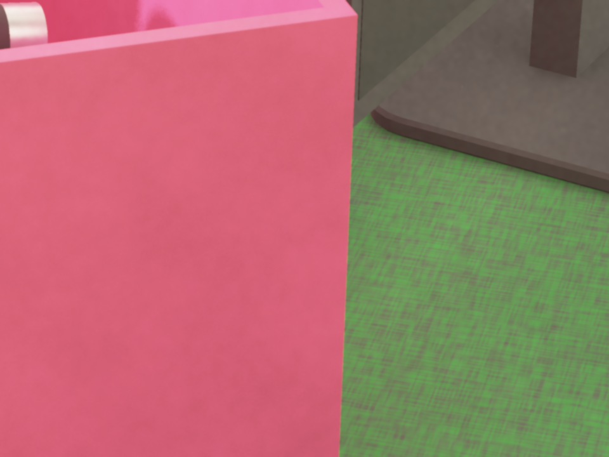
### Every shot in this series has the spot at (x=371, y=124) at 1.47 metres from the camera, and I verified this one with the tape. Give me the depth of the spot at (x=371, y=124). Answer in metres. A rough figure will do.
1.47 metres, going by the figure you gave.

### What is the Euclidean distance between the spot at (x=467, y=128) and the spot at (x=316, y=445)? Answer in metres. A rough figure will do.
0.33 metres

